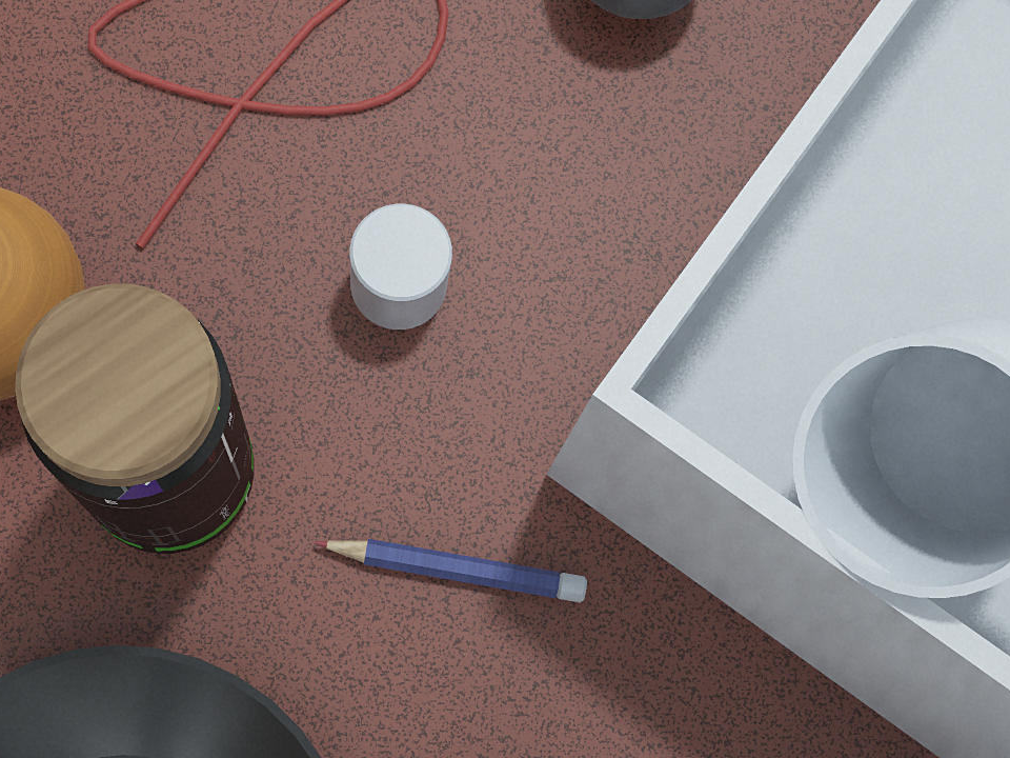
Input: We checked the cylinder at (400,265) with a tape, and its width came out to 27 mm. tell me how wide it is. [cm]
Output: 2.7 cm.
